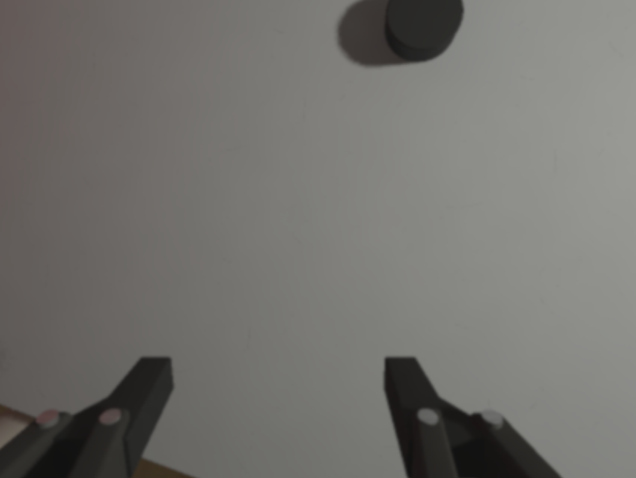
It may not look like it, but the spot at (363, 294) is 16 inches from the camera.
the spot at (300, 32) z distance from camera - 15 inches
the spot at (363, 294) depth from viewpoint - 16 inches
